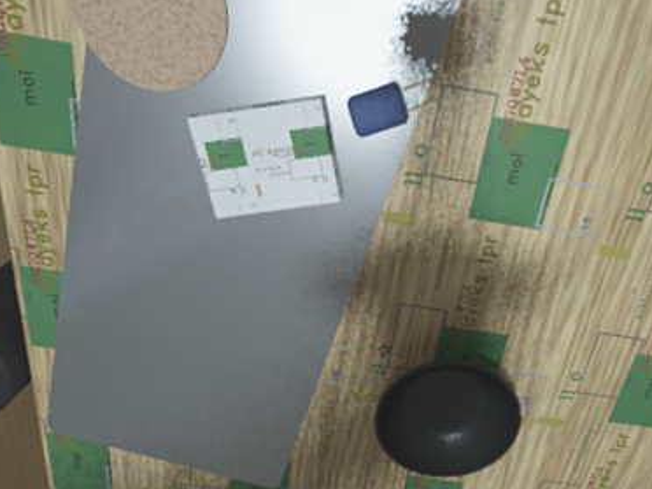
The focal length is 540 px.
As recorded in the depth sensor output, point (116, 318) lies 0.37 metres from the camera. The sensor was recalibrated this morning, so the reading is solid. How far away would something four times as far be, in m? Going by the figure you gave, it's 1.48 metres.
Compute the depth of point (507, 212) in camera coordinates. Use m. That's 0.314 metres.
